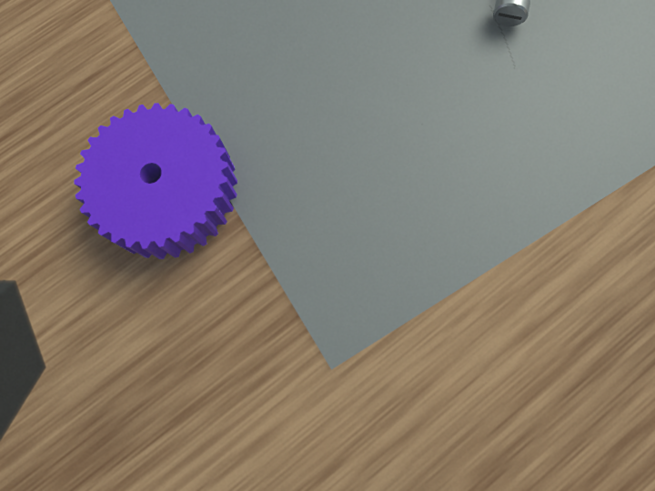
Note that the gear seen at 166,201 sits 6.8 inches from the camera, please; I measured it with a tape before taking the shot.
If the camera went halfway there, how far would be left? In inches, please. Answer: 3.4
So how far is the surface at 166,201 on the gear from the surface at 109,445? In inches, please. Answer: 3.2
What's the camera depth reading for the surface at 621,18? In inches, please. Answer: 7.9
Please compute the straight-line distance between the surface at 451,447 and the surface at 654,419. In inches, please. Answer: 2.6
